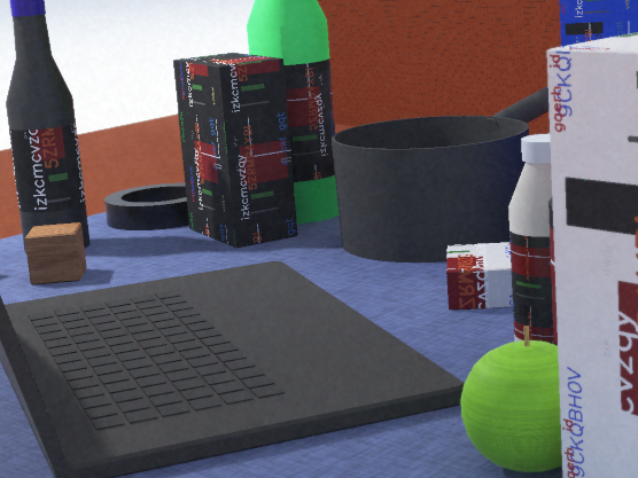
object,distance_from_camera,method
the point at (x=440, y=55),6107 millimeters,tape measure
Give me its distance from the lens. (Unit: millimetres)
6107
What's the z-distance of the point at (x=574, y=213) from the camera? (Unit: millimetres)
702
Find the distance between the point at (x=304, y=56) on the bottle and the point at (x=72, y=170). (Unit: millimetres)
265
